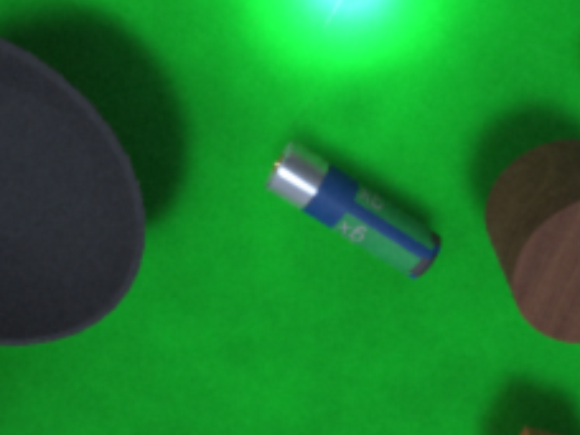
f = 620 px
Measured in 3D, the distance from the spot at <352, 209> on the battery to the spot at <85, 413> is 7.2 inches.
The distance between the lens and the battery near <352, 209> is 9.1 inches.
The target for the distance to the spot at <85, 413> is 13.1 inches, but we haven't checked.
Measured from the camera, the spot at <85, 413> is 12.4 inches away.
